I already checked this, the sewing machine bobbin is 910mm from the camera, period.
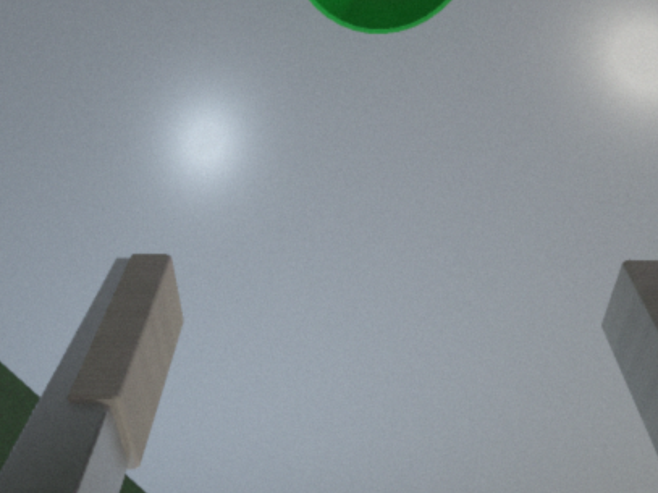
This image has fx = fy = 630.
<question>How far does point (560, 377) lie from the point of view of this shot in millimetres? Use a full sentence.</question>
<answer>Point (560, 377) sits 679mm from the camera.</answer>
